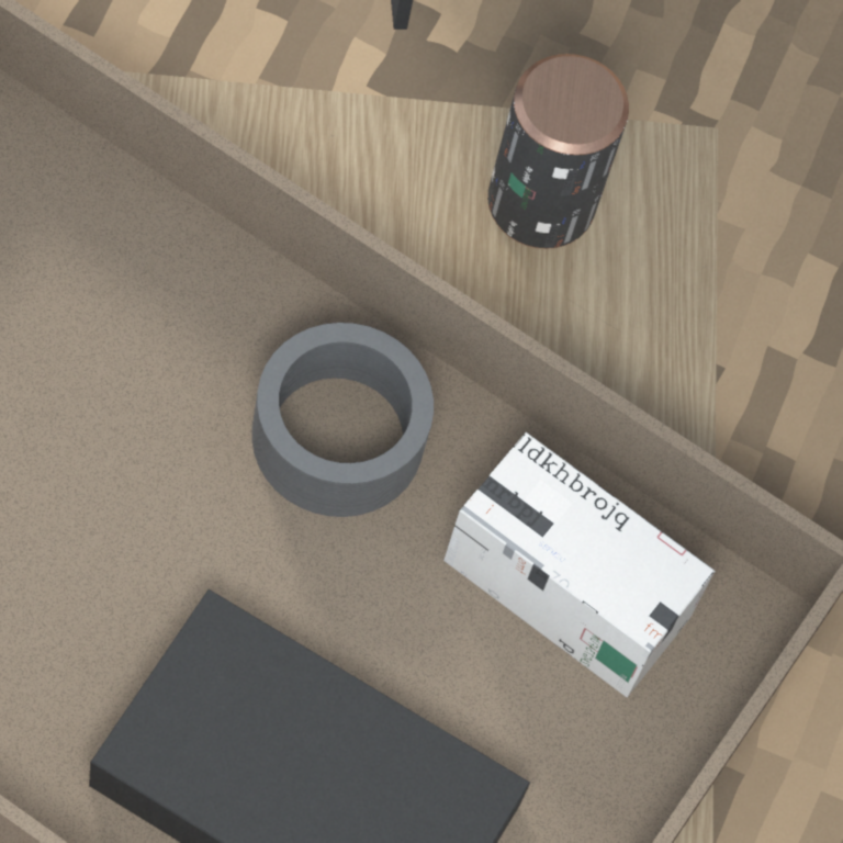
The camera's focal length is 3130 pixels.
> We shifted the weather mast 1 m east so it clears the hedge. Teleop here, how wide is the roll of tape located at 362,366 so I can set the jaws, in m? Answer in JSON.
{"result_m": 0.1}
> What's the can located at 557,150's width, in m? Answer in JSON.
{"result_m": 0.06}
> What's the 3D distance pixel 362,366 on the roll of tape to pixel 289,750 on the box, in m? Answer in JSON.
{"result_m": 0.25}
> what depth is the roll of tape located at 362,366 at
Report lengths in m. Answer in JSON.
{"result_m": 1.81}
